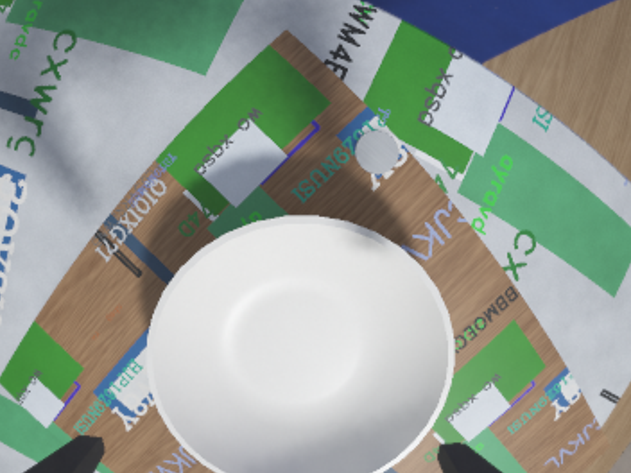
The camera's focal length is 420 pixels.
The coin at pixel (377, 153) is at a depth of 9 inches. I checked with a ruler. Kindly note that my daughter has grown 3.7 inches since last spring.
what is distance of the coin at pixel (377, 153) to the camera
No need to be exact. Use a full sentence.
The camera is separated from the coin at pixel (377, 153) by 9 inches.
